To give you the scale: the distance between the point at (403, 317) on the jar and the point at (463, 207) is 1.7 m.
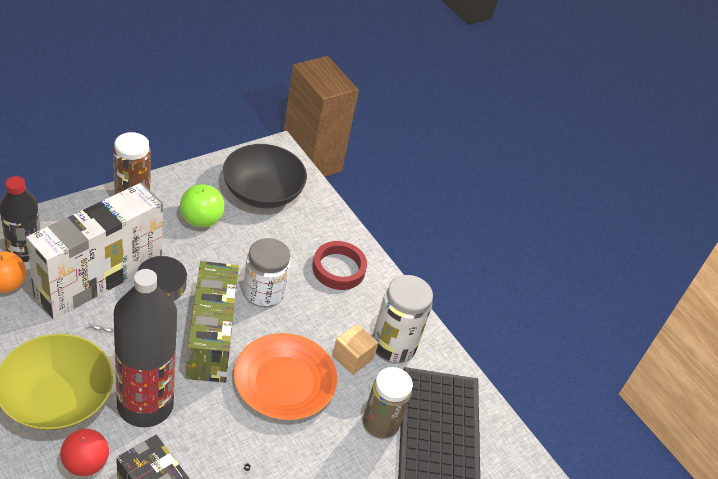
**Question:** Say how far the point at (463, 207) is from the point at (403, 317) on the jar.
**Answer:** 1.7 m

